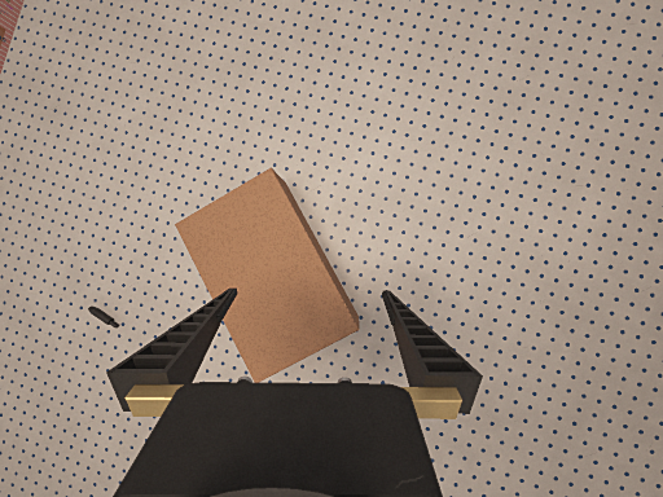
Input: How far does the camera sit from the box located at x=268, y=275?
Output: 9.8 inches from the camera.
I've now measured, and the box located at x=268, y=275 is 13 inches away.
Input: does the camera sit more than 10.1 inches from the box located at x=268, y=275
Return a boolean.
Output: True
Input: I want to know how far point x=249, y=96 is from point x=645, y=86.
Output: I get 22.3 inches.
